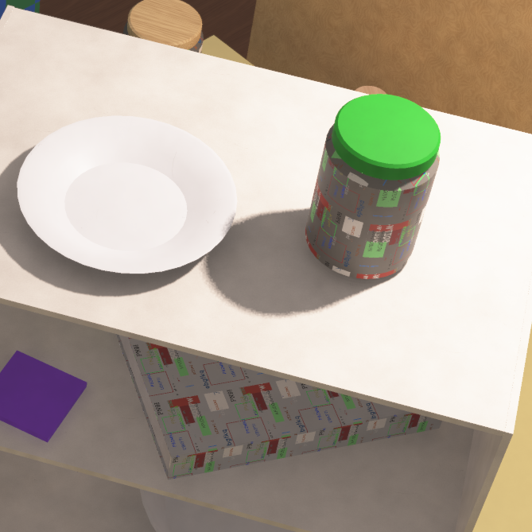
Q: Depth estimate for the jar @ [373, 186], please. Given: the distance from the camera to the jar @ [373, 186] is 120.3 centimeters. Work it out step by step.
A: Distance from the camera = 120.3 cm, as given
So the depth is 120.3 cm.
